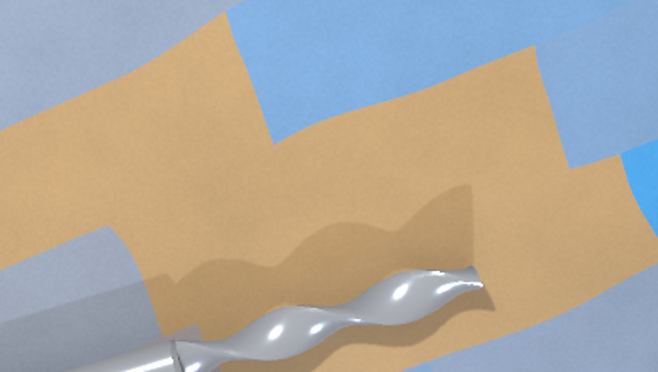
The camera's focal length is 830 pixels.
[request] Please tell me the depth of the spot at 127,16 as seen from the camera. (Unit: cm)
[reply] ~15.7 cm
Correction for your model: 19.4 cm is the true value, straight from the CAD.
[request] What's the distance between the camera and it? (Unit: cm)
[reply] 19.4 cm
